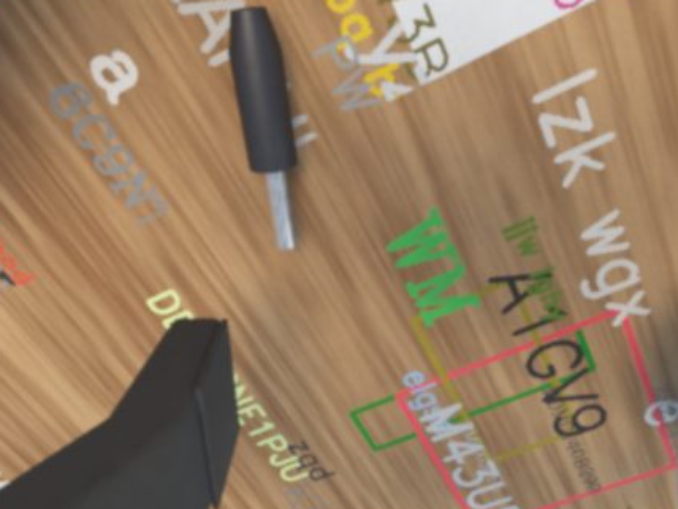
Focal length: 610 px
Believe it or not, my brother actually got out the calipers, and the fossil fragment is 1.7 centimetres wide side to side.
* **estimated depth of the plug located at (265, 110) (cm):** 11.1
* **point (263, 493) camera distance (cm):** 16.9
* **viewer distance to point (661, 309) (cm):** 13.9
